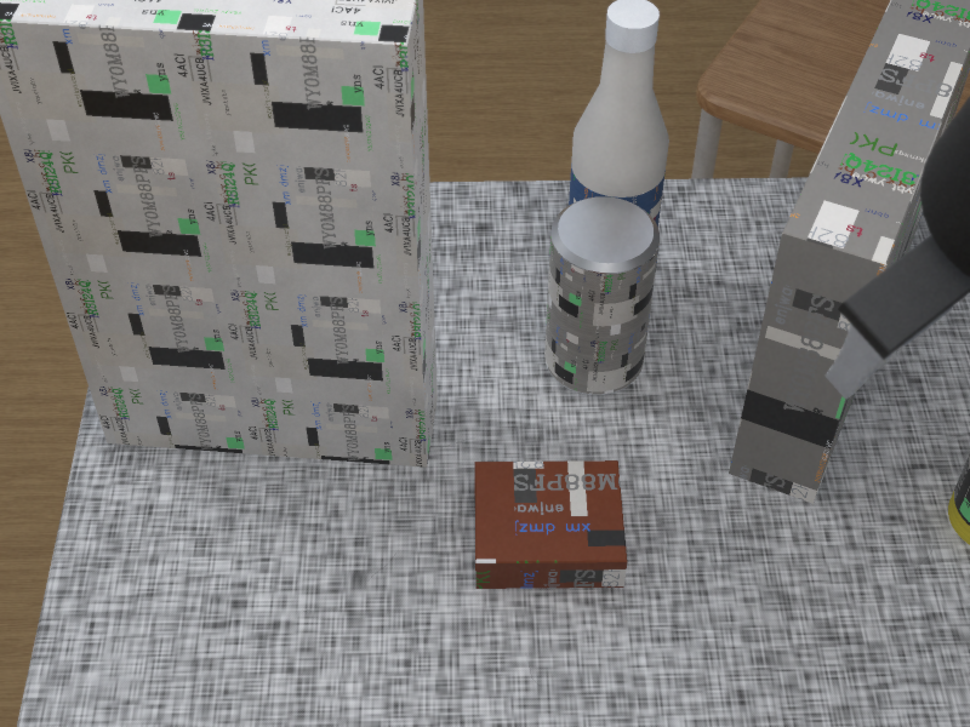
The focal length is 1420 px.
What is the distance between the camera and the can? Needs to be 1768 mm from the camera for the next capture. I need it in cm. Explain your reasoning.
Physical size ≈ 6.4 cm
Endpoints: (548, 292), (651, 298)
Size in pixels = √((651 - 548)² + (298 - 292)²) = 103 px
Distance from the camera = focal length × physical size / size in pixels = 1420 × 6.4 / 103 = 88.2 cm
